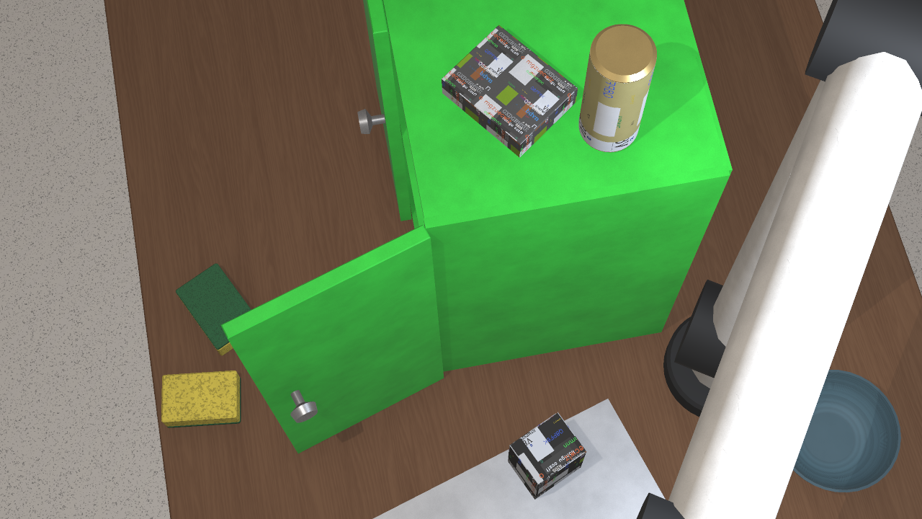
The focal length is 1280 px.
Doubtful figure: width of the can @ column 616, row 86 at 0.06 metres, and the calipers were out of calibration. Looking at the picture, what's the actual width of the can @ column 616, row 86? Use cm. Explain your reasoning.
Distance ≈ 103.4 cm
Edges: (585, 81), (647, 94)
Apparent size = √((647 - 585)² + (94 - 81)²) = 63 px
Physical size = distance · apparent size / focal length = 103.4 · 63 / 1280 = 5.1 cm
